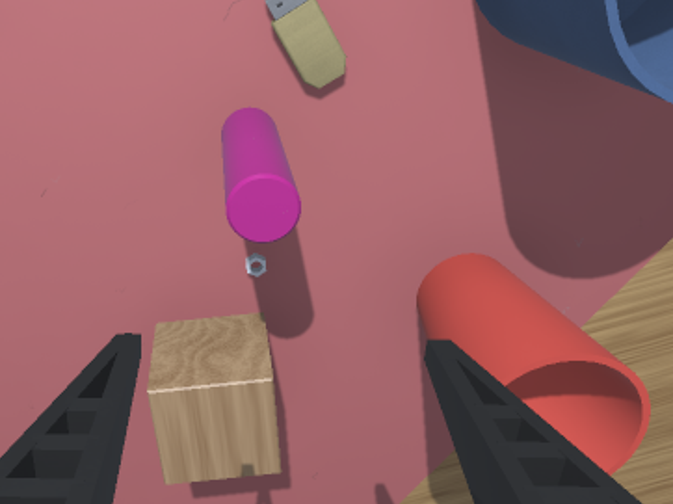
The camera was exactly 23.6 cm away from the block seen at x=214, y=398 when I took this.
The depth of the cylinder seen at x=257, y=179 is 17.3 cm.
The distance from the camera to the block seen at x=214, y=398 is 23.6 cm.
